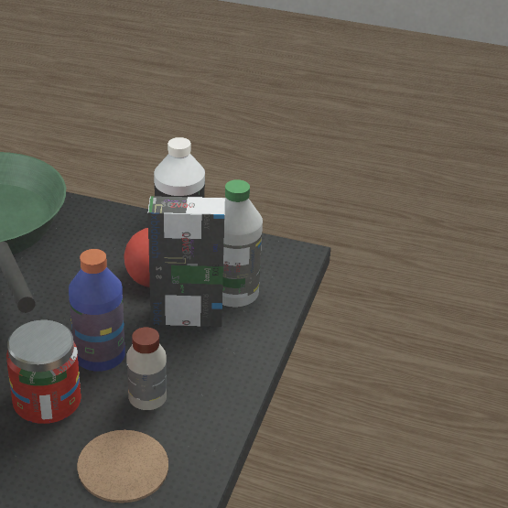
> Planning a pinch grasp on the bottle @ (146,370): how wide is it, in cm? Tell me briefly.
4.4 centimeters, roughly.
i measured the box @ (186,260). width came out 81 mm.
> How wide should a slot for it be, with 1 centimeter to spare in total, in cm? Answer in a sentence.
That would be 9.1 centimeters.
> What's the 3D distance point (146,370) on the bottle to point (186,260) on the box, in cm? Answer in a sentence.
I get 14.6 centimeters.
